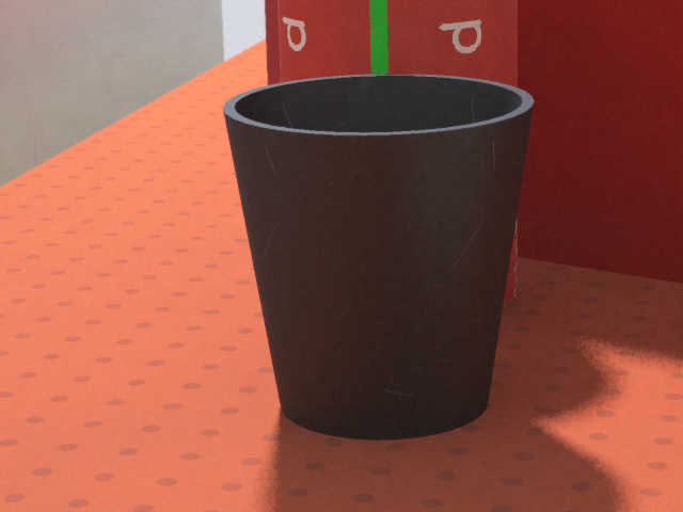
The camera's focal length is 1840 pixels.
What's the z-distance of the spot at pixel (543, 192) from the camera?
That's 631 mm.

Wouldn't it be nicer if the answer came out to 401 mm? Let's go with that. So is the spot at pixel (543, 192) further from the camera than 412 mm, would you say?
Yep.

